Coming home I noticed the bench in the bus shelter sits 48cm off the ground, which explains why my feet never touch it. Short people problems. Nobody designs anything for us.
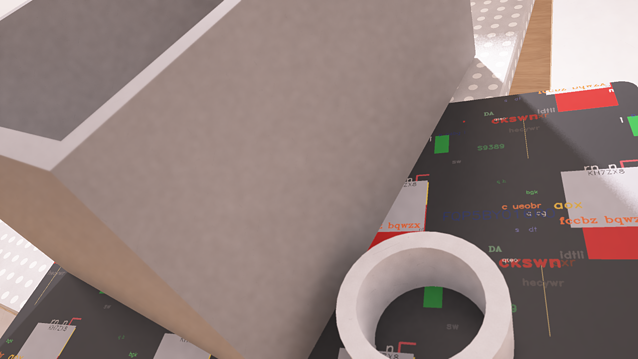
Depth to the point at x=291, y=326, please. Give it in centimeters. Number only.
29.1
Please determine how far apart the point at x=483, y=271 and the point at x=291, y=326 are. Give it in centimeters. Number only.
12.5
